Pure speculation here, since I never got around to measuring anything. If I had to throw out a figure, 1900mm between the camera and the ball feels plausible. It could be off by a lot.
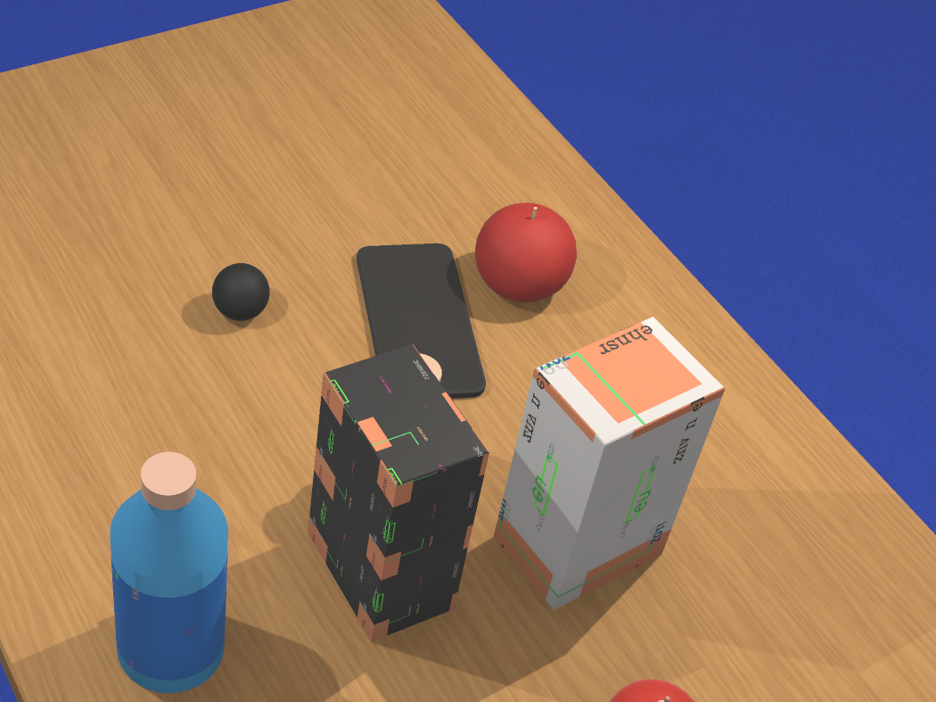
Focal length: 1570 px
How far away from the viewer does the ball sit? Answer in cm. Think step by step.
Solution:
True size ≈ 4.2 cm
Opposite edges: (212, 292), (269, 292)
Size in pixels = 269 - 212 = 57 px
Distance = focal length · true size / size in pixels = 1570 · 4.2 / 57 = 115.7 cm
